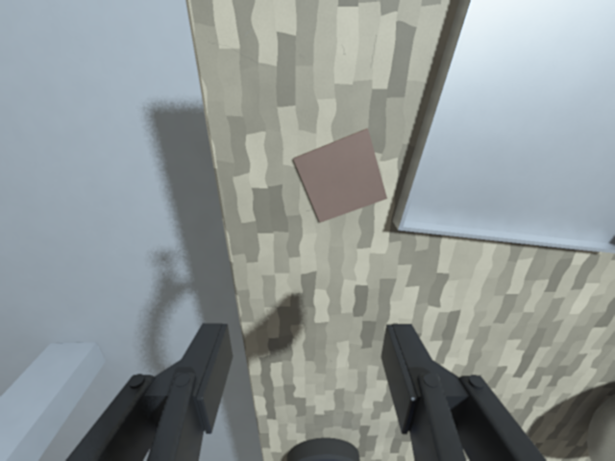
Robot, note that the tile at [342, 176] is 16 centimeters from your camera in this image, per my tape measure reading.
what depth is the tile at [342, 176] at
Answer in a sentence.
In camera coordinates, the tile at [342, 176] has a depth of 16 centimeters.
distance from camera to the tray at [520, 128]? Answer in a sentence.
The camera is separated from the tray at [520, 128] by 14.9 centimeters.
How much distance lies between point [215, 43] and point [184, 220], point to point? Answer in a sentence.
A straight line from point [215, 43] to point [184, 220] would be 93.7 centimeters long.
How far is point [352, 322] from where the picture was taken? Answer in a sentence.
The z-distance from the camera to point [352, 322] is 21.7 centimeters.
